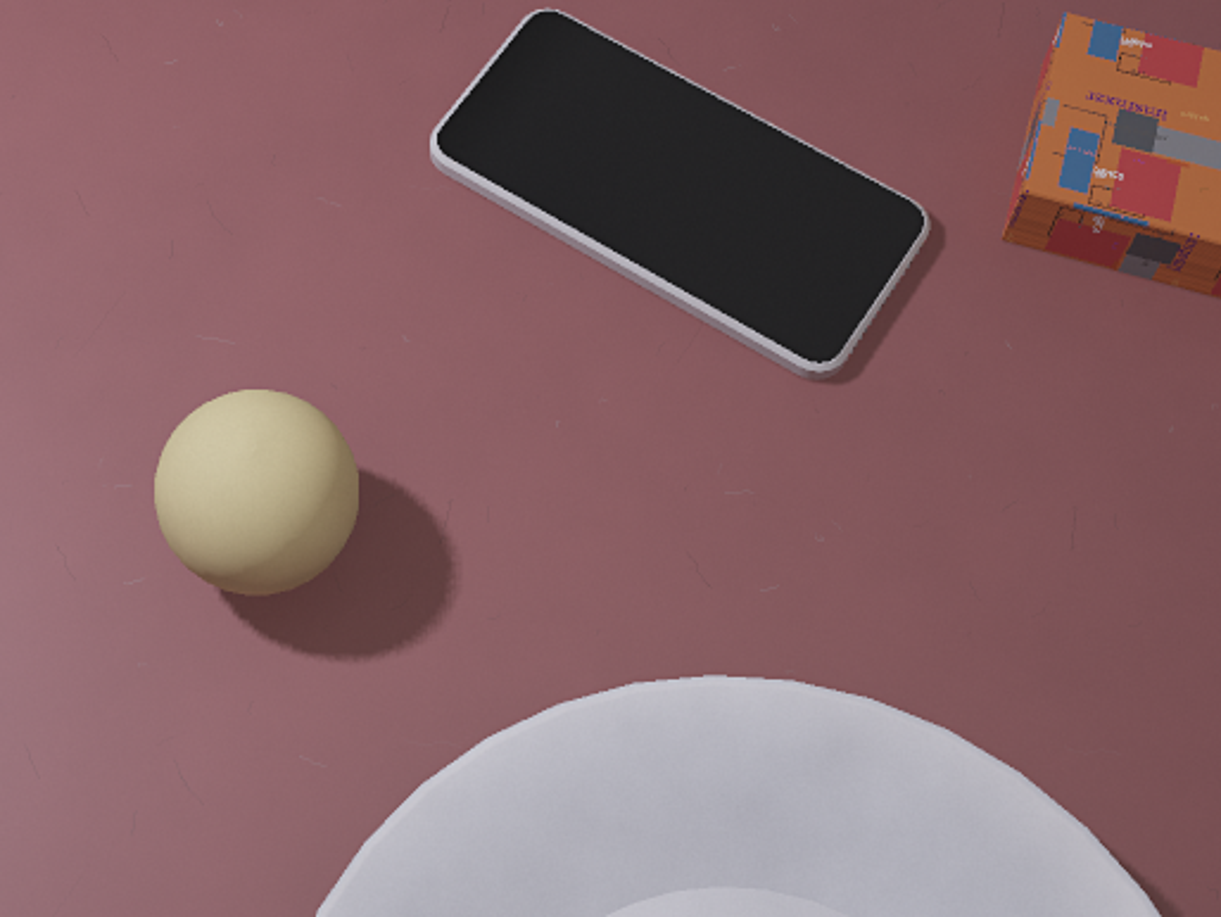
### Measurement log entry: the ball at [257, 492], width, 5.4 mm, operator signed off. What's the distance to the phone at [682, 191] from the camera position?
about 71.1 cm

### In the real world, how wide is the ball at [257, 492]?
Roughly 5.4 cm. The 5.4 mm figure must have the wrong number or unit.

